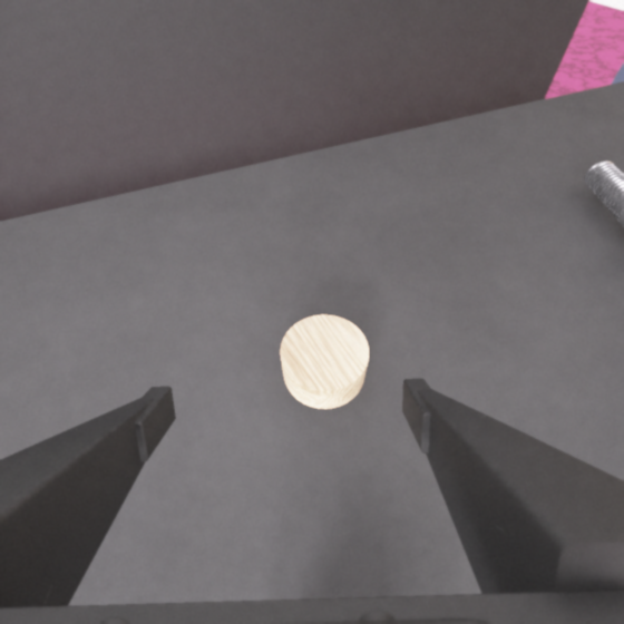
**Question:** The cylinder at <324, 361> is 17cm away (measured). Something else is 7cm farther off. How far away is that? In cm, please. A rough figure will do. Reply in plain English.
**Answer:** That comes to 24cm.

